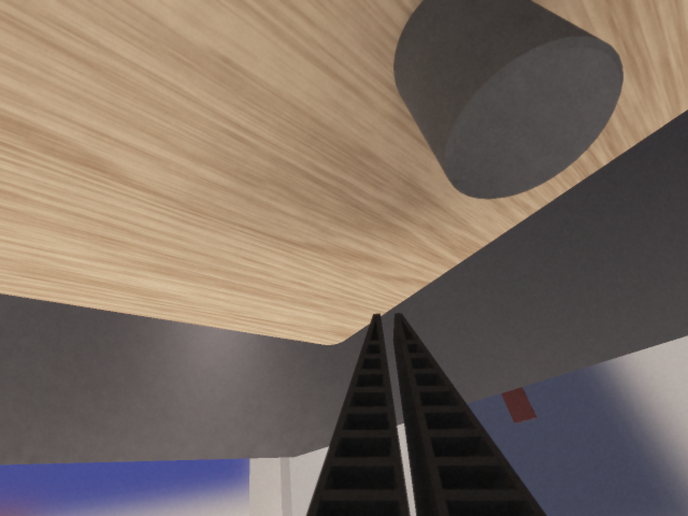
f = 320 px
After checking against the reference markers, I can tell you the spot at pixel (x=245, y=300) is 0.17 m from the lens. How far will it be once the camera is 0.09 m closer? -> Going by the figure you gave, it's 0.08 m.
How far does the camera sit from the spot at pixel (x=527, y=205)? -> That's 0.15 m.
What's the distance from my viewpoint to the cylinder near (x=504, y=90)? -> That's 0.05 m.
